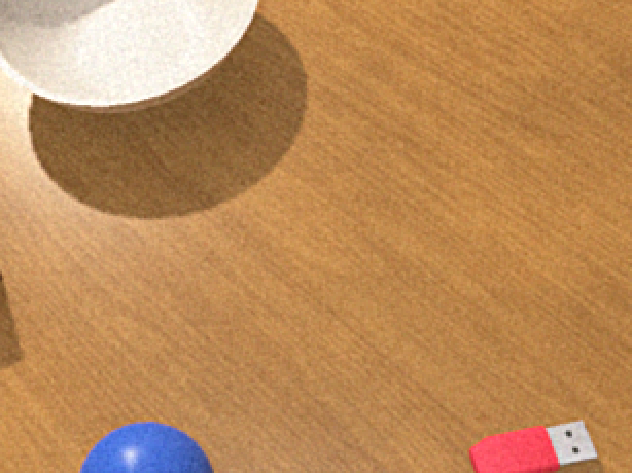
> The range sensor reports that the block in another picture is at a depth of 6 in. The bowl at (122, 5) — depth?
I'd say 14 in.
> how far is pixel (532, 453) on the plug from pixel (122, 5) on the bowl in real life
Somewhere around 10 in.
